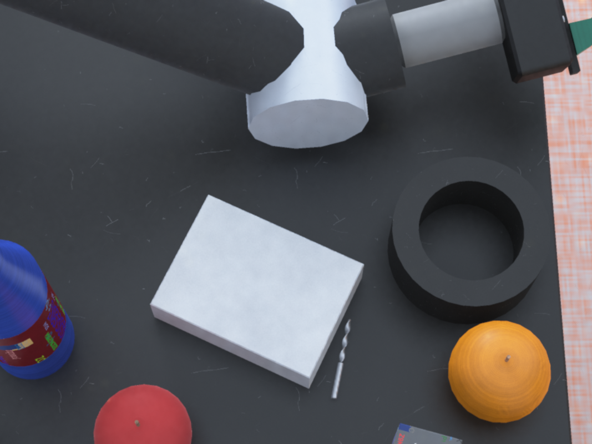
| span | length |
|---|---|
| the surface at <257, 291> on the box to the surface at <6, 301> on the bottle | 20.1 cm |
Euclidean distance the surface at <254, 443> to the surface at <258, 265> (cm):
12.7
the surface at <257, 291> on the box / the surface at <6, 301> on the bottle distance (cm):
20.1
